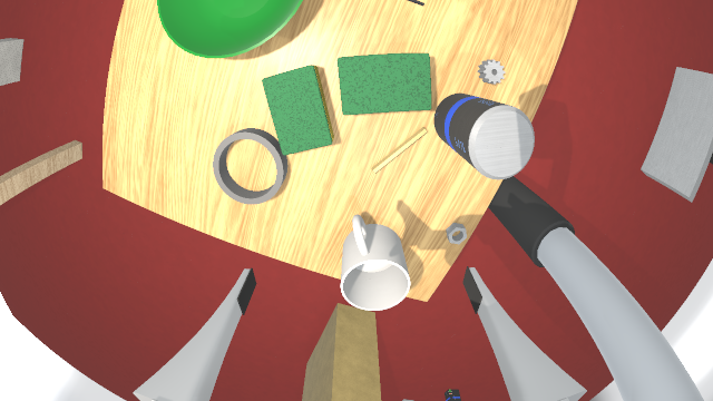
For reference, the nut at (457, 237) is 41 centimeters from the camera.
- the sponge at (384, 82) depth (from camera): 29.1 centimeters
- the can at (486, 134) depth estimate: 22.4 centimeters
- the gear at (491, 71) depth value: 31.2 centimeters
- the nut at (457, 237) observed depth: 41 centimeters
